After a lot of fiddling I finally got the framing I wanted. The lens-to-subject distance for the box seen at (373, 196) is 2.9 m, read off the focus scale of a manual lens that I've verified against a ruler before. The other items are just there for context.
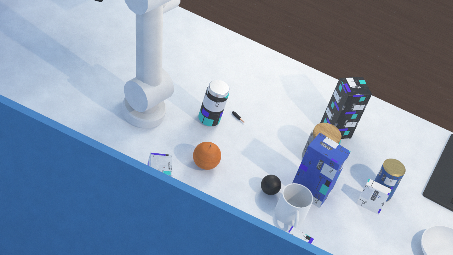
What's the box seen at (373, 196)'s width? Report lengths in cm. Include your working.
Depth = 290.0 cm (given)
Endpoints: (362, 190), (384, 202)
Apparent size = √((384 − 362)² + (202 − 190)²) = 25 px
Focal length ≈ 1050 px
Actual size = depth × apparent size / focal length = 290.0 × 25 / 1050 = 6.9 cm
